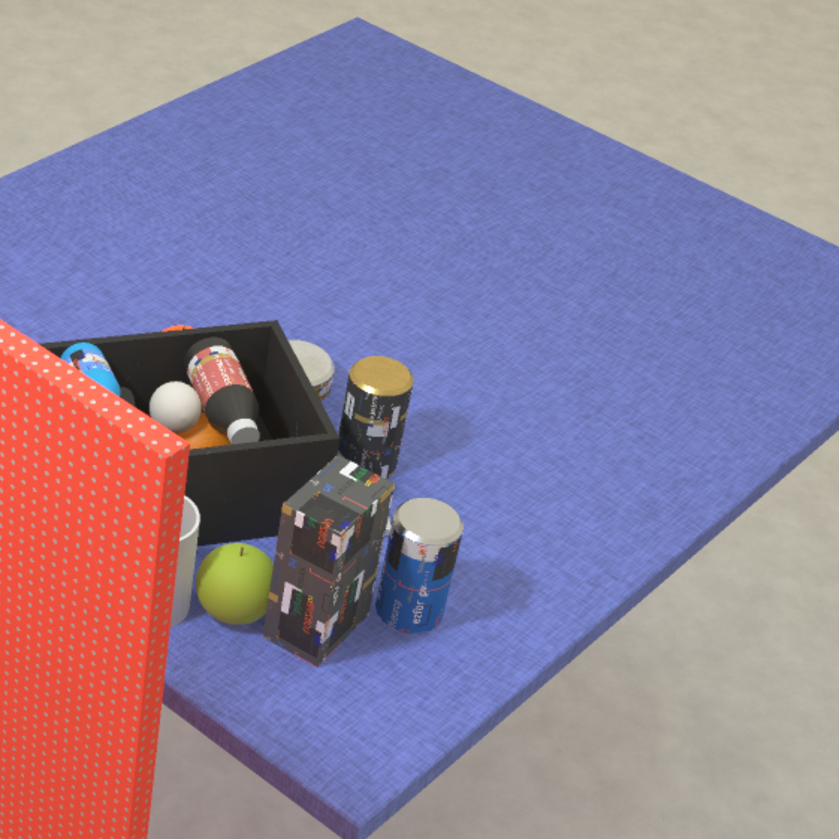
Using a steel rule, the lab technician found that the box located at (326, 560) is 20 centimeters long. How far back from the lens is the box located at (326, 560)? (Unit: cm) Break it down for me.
True span ≈ 20.0 cm (from the question)
Edge pixels: (305, 659), (345, 460)
Span in the image = √((345 - 305)² + (659 - 460)²) = 203 px
Focal length ≈ 1900 px
Distance from the camera = focal length × true span / span in the image = 1900 × 20.0 / 203 = 187.2 cm
